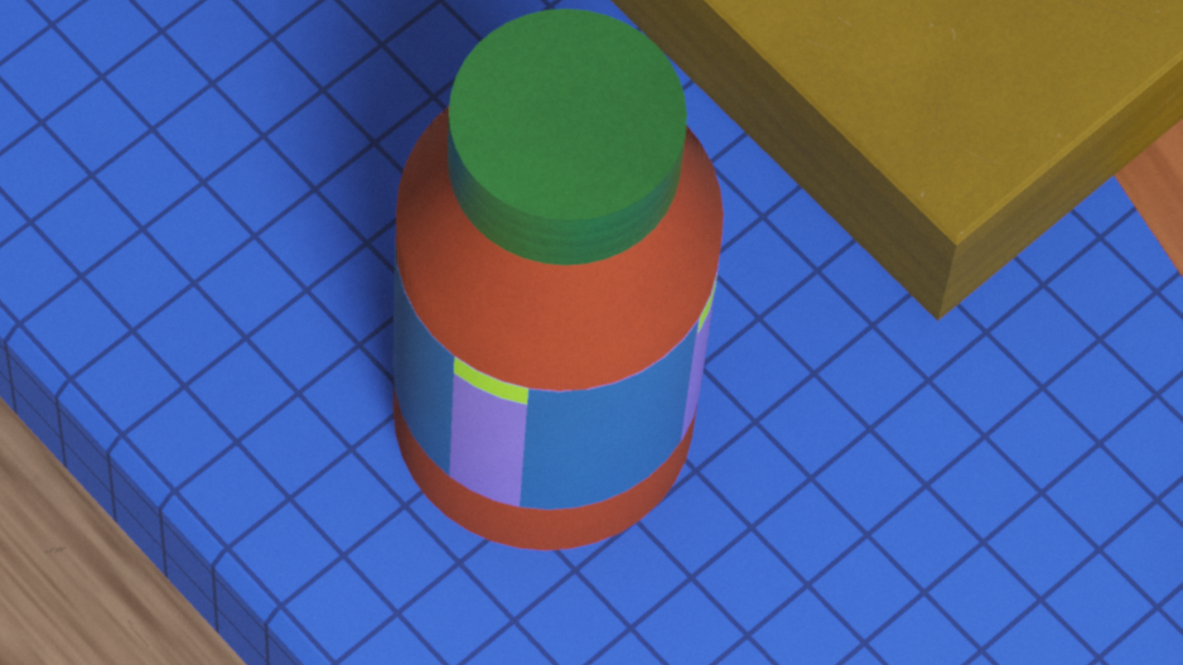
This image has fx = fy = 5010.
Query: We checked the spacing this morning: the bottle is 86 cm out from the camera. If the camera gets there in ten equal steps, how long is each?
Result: 8.6 cm
